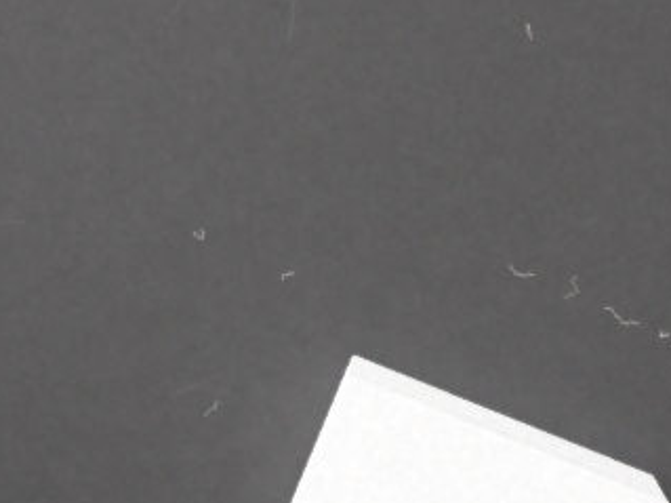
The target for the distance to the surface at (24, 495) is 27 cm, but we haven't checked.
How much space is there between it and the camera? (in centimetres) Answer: 22.1
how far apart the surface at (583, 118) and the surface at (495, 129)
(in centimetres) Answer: 1.3
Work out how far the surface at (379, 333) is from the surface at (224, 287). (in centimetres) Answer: 2.4
